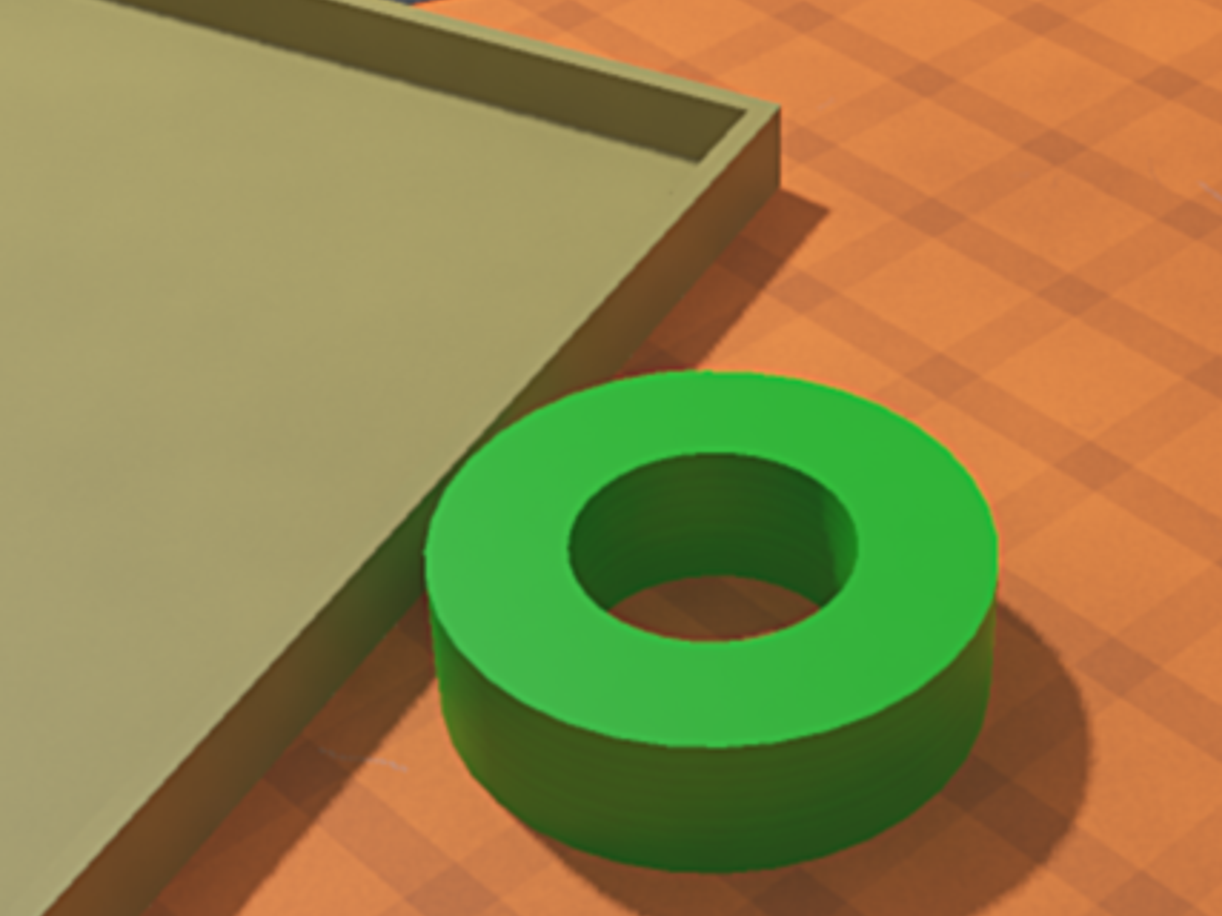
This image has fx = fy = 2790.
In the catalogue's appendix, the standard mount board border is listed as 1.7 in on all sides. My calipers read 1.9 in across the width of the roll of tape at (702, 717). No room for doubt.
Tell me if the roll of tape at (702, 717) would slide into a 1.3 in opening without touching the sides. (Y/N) N
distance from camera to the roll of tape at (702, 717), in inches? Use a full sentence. The camera is separated from the roll of tape at (702, 717) by 9.1 in.
